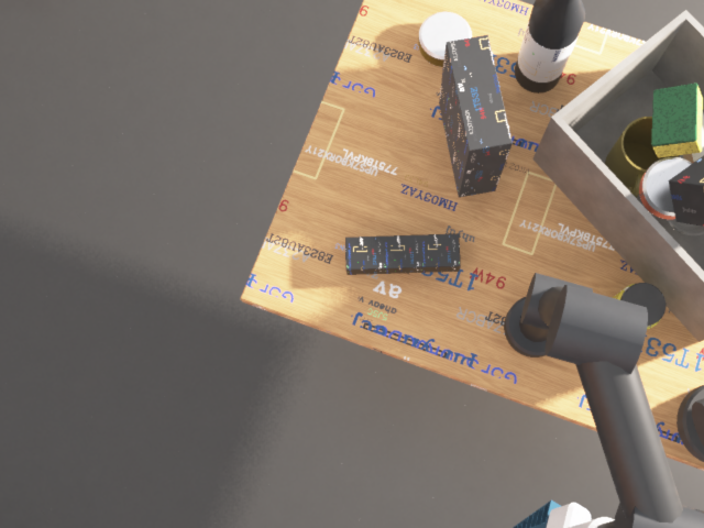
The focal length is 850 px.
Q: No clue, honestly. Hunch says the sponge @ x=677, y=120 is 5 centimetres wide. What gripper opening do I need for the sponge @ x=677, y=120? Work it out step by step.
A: Depth ~ 118.4 cm
Edges: (652, 120), (701, 120)
Apparent size = 701 - 652 = 49 px
Physical size = depth * apparent size / focal length = 118.4 * 49 / 850 = 6.8 cm
